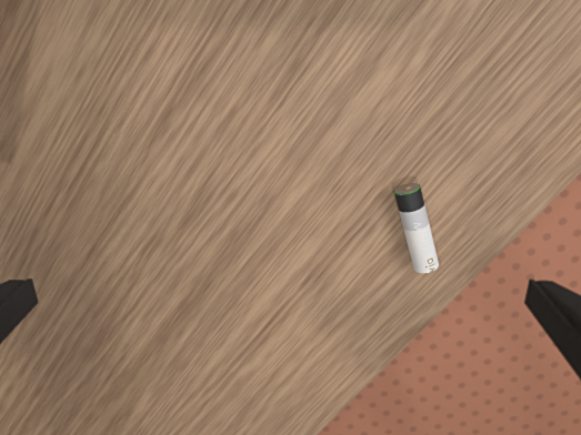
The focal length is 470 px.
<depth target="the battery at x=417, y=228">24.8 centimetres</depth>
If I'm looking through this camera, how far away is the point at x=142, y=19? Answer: approx. 22.7 centimetres
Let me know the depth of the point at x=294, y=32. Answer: approx. 22.5 centimetres
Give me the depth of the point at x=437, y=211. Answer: approx. 25.9 centimetres
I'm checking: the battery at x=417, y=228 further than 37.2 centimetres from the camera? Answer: no
